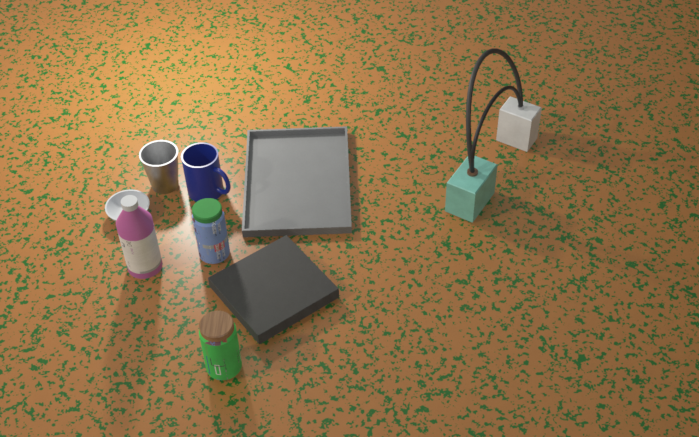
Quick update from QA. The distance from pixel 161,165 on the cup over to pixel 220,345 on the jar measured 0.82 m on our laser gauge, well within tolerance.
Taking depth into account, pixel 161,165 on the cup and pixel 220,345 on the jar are 0.82 m apart.
